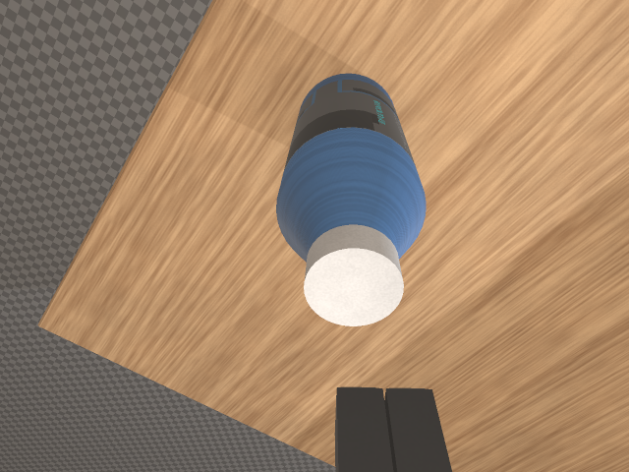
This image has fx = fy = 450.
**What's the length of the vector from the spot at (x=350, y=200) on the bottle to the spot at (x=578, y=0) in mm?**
180mm

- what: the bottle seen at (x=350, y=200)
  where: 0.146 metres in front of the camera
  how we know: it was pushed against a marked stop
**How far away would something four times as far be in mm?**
584mm

